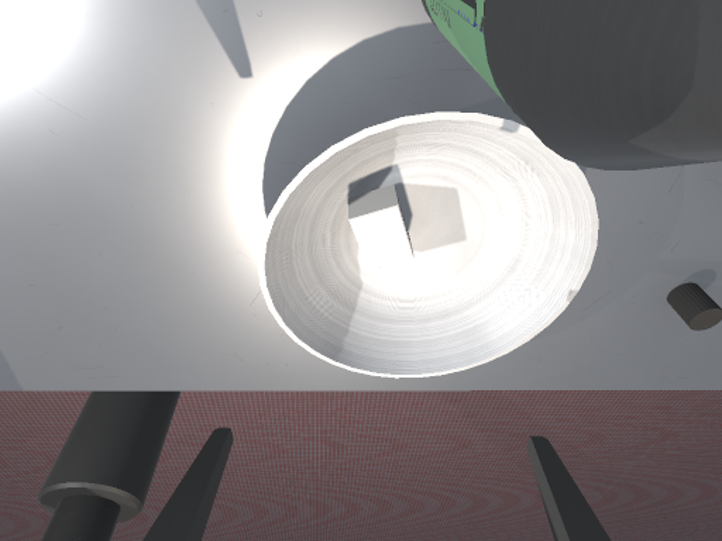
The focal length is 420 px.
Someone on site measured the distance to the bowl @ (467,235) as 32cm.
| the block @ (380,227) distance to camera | 27cm |
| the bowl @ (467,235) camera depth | 32cm |
